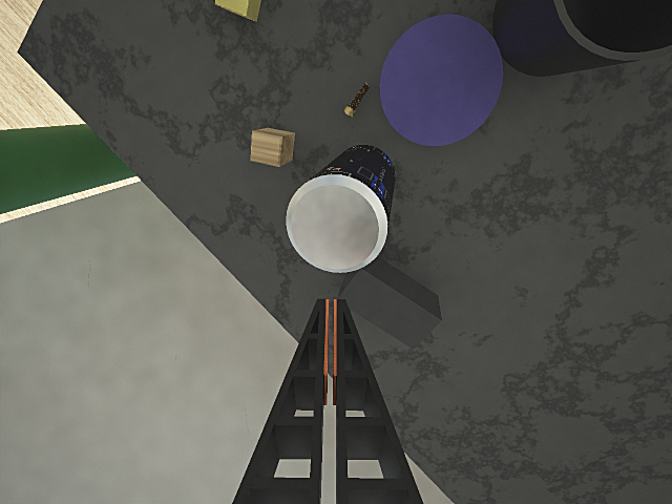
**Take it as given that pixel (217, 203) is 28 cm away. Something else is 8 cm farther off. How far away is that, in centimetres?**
Going by the figure you gave, it's 36 cm.

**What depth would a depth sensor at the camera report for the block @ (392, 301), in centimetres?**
25 cm.

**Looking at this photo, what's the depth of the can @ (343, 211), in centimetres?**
It's 14 cm away.

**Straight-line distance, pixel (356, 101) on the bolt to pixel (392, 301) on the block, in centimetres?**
14 cm

